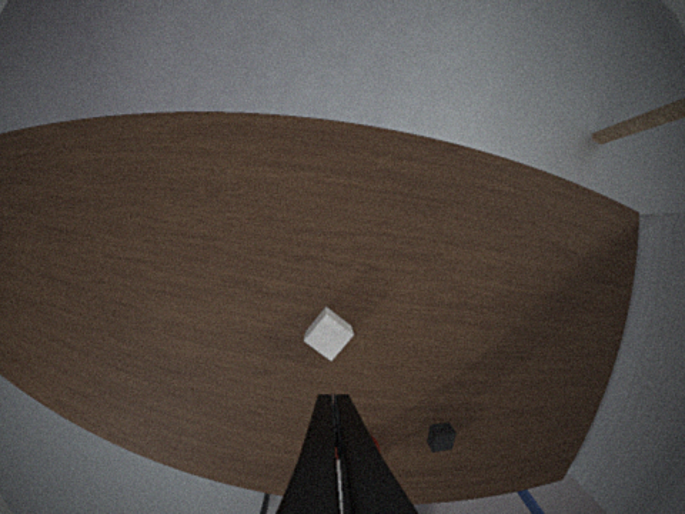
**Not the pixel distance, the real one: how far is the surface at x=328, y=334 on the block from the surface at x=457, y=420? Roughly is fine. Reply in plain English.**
Around 30 centimeters.

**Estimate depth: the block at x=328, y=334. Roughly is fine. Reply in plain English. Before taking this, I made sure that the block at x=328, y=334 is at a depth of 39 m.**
39 m can't be right. It looks like about 39 centimeters.

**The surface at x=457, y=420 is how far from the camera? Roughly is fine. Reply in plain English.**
Approximately 46 centimeters.

